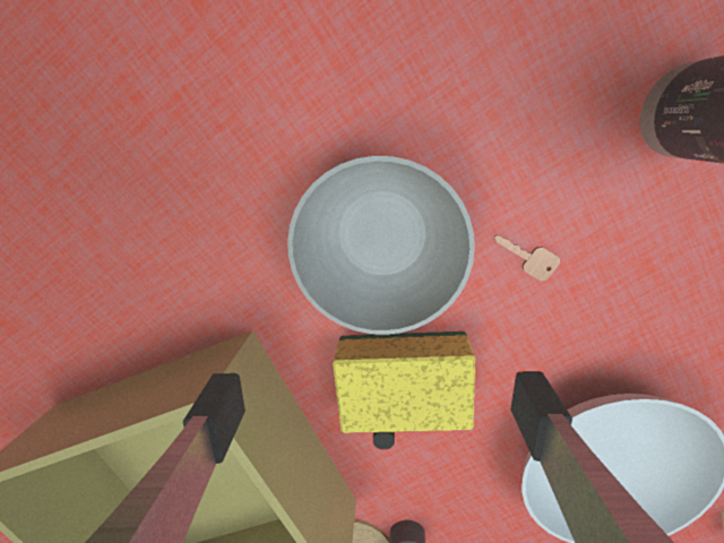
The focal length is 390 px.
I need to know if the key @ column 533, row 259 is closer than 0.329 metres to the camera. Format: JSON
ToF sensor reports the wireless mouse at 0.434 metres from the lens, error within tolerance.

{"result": true}

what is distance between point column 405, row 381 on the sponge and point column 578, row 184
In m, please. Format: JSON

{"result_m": 0.188}

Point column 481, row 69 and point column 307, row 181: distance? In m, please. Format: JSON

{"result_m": 0.138}

